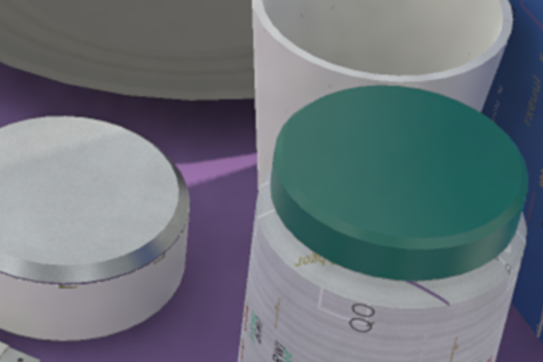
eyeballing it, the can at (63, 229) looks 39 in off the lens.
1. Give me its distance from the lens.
22.7 in
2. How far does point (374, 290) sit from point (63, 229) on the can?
6 in
